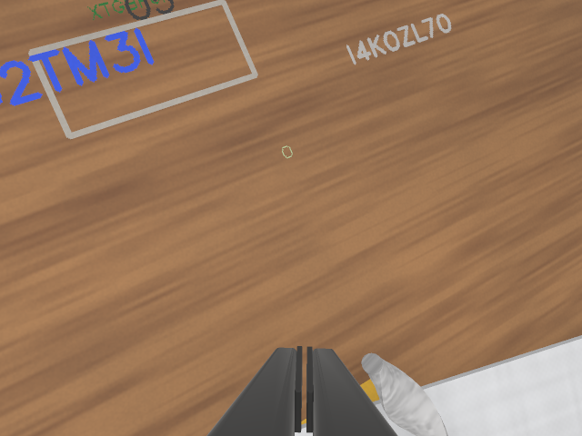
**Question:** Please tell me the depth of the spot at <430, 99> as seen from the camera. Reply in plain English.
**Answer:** About 132 mm.

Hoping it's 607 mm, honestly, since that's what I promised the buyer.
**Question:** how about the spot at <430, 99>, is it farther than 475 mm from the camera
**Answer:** No

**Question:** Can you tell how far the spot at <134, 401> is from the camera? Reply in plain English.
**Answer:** Around 101 mm.

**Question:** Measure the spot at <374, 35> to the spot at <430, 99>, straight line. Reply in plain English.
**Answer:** Looks like 25 mm.

